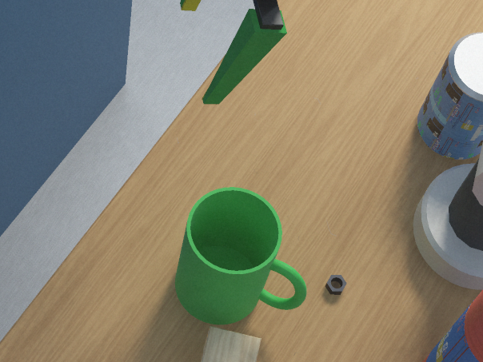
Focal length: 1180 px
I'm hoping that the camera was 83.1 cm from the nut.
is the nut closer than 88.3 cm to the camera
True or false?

false

